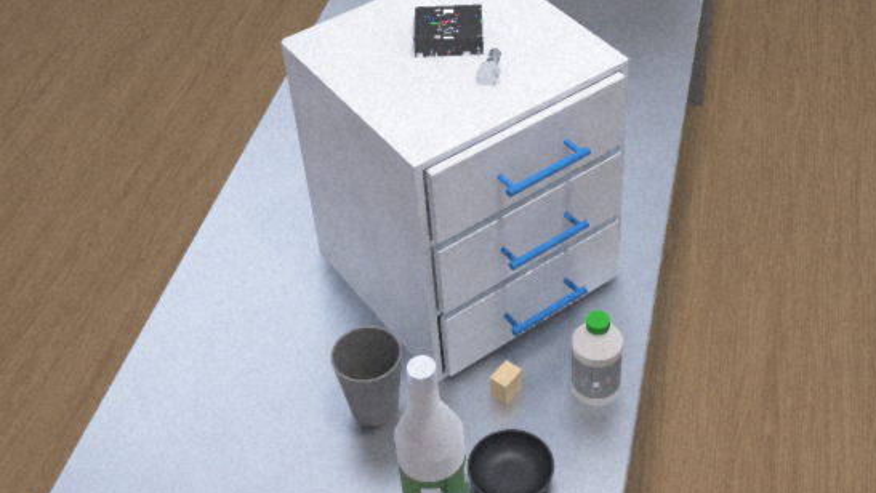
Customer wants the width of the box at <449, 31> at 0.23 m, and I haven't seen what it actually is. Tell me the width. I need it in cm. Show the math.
Depth ~ 151.0 cm
Endpoints: (413, 32), (482, 29)
Size in pixels = sqrt((482 - 413)**2 + (32 - 29)**2) = 69 px
Focal length ~ 1210 px
True size = depth * size in pixels / focal length = 151.0 * 69 / 1210 = 8.6 cm
